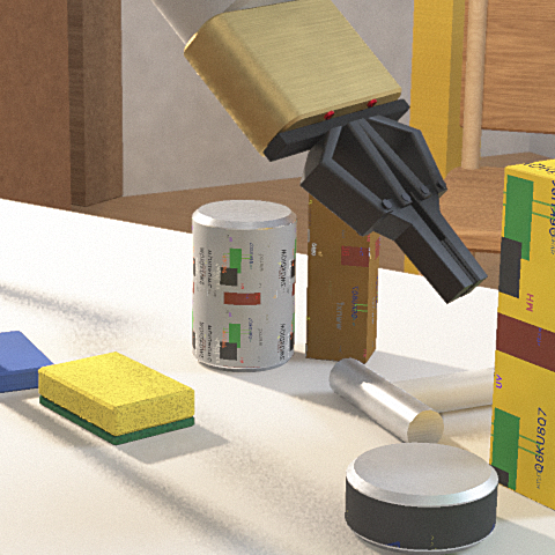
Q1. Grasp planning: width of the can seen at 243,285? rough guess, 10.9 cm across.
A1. 7.3 cm.

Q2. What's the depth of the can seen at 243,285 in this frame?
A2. 116.1 cm.

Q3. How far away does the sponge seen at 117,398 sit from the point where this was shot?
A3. 105.1 cm.

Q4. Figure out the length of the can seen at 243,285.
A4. 12.4 cm.

